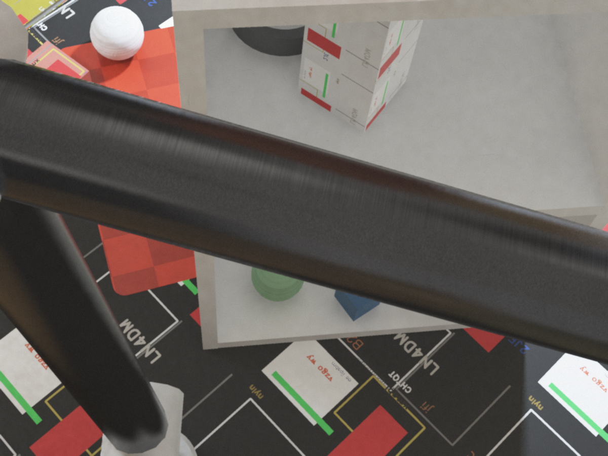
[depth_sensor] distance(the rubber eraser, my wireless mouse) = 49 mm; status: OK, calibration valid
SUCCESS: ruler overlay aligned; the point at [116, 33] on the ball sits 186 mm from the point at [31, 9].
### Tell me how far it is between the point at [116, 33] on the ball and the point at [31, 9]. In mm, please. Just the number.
186

